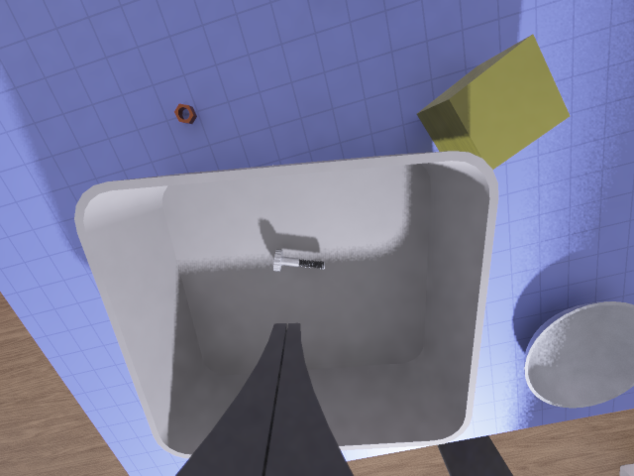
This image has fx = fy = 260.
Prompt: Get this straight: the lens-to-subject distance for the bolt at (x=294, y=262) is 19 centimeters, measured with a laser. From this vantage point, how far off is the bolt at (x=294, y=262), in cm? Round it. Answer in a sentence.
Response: The bolt at (x=294, y=262) sits 19 centimeters from the camera.

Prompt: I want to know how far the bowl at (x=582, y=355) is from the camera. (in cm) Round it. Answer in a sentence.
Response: The distance between the lens and the bowl at (x=582, y=355) is 23 centimeters.

